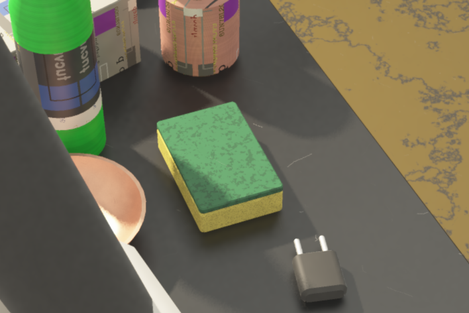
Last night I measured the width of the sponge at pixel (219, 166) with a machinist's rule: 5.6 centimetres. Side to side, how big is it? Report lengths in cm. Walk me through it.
Physical size ≈ 5.6 cm (as stated)
There's nothing to calculate: the width is 5.6 cm.
